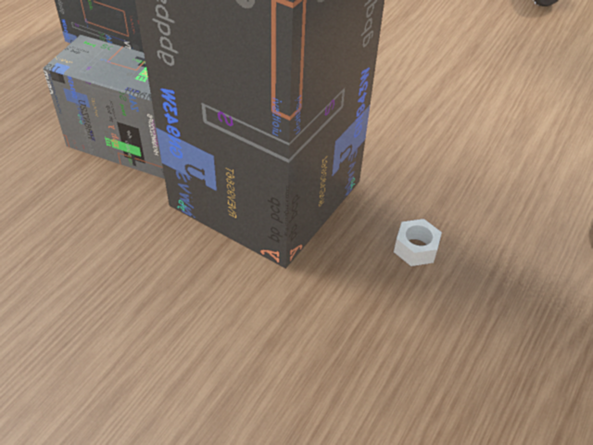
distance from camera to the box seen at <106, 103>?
32.8 centimeters
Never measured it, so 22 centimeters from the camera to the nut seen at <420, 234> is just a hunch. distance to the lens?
32.7 centimeters
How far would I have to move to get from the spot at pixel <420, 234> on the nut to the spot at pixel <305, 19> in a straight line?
13.8 centimeters
